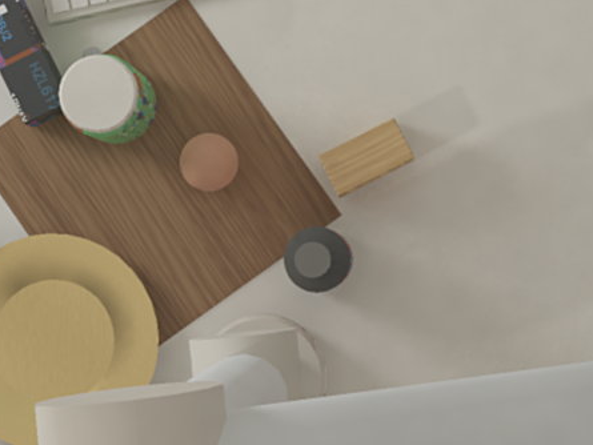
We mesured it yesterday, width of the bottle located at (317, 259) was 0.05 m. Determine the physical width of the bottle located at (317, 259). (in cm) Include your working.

Physical size = 5.0 cm (from the question)
Answer: 5.0 cm
